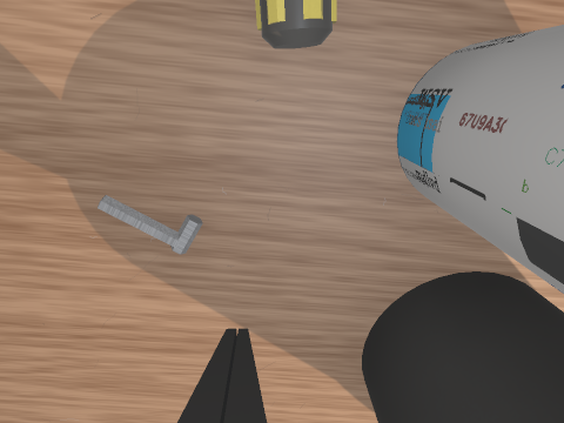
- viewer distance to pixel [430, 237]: 0.132 m
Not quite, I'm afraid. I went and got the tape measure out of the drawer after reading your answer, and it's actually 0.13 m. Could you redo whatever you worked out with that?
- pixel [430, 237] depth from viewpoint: 0.13 m
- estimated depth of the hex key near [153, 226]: 0.119 m
